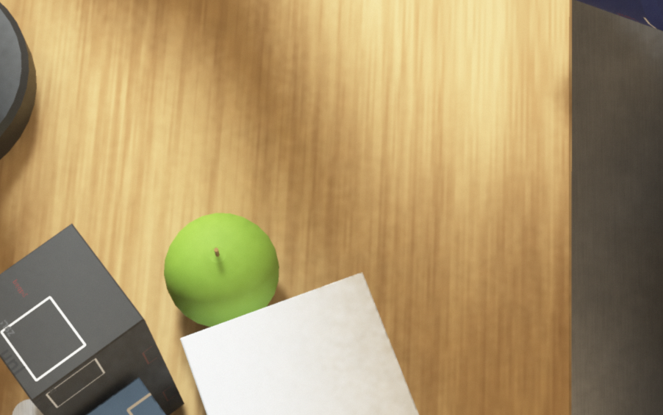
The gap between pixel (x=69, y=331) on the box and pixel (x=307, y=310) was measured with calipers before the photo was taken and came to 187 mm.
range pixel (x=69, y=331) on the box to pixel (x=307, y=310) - 187 mm
